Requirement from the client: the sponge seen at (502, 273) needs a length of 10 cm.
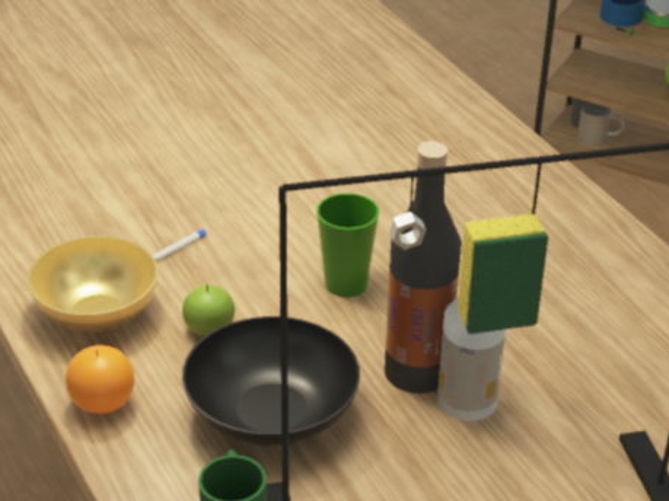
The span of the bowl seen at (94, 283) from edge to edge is 14.9 cm.
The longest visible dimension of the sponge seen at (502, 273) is 10.3 cm.
